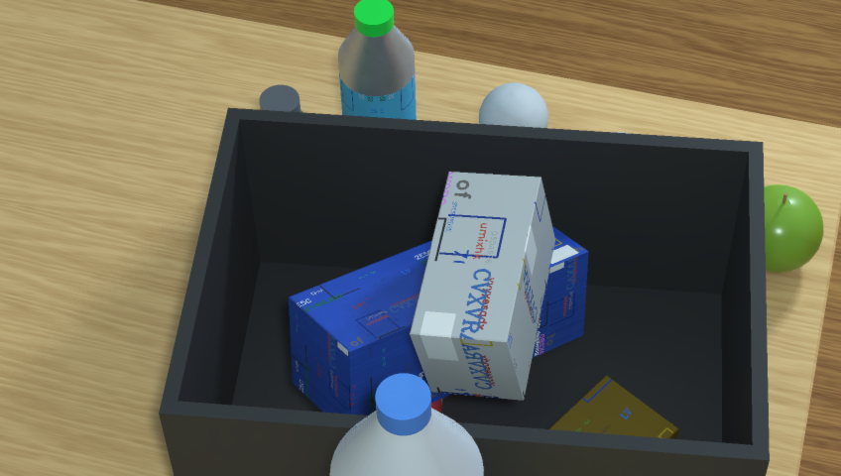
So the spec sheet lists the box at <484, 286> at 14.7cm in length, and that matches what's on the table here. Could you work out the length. The overall length of the box at <484, 286> works out to 14.7cm.
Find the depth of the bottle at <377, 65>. Relative to the camera, the bottle at <377, 65> sits at a depth of 138.7cm.
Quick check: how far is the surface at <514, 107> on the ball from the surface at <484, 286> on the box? A straight line from the surface at <514, 107> on the ball to the surface at <484, 286> on the box would be 32.6cm long.
